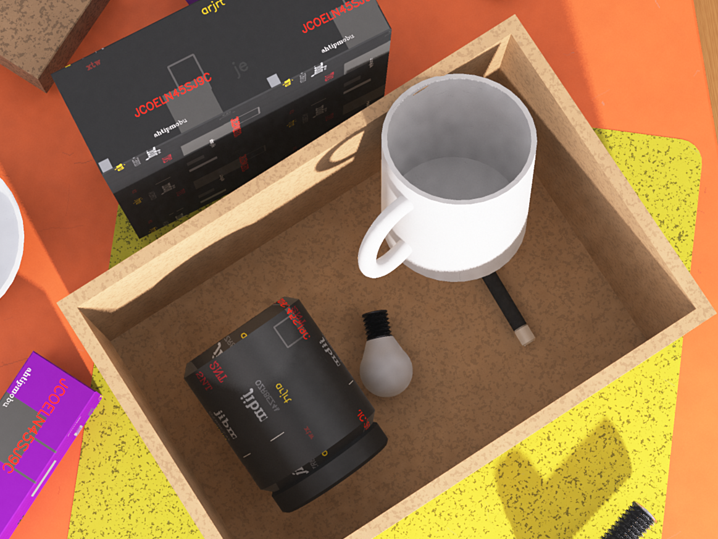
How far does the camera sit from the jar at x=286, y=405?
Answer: 113 cm
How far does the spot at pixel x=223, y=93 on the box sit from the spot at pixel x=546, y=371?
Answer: 31 cm
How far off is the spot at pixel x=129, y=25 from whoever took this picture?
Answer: 129 cm
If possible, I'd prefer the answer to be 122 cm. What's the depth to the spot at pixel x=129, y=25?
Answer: 129 cm
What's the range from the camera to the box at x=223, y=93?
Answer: 107 cm
